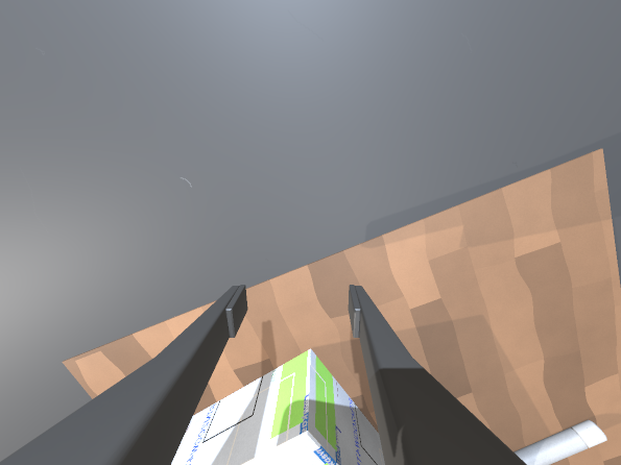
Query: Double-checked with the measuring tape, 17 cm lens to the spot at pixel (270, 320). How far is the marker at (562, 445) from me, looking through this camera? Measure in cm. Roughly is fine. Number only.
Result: 18
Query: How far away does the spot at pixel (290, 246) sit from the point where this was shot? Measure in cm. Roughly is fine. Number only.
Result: 16
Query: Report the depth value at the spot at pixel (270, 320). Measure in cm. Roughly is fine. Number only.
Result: 17
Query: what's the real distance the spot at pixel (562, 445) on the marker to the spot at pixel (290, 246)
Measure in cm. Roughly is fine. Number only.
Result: 25
